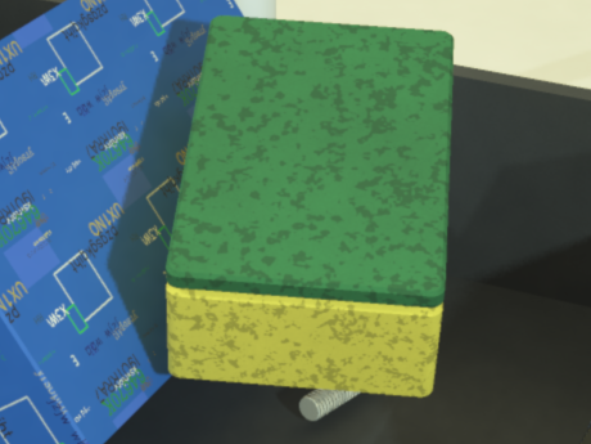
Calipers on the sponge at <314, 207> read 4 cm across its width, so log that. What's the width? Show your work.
Real span ≈ 4.0 cm (as stated)
There's nothing to calculate: the width is 4.0 cm.
